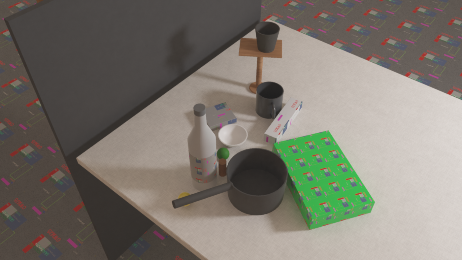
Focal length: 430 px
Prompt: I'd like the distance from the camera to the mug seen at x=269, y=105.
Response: about 1.42 metres

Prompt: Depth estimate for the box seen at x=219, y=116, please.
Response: about 1.43 metres

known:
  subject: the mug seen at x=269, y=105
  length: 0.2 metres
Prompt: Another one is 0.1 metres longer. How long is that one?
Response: 0.3 metres

